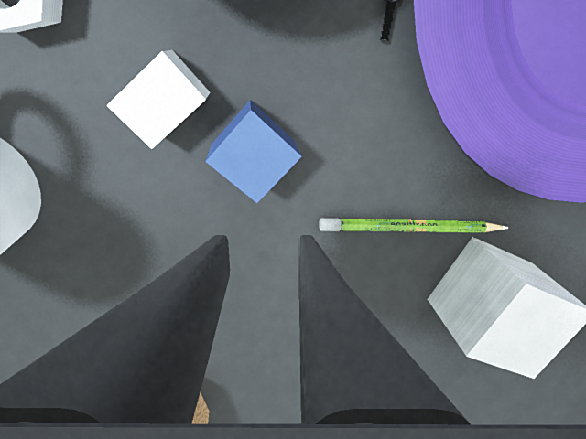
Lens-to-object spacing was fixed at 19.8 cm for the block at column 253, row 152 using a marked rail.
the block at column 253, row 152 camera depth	19.8 cm
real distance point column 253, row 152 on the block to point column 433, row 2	11.9 cm
